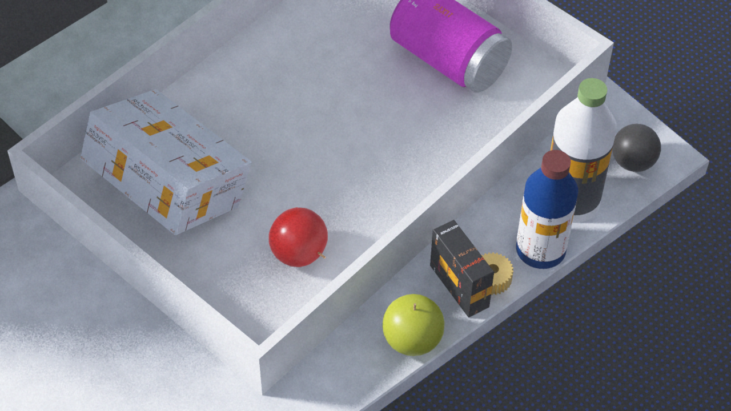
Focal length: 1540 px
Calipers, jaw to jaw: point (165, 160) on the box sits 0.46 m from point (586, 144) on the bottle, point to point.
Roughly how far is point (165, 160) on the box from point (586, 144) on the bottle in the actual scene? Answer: 0.46 m
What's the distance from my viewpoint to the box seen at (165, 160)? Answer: 1.69 m
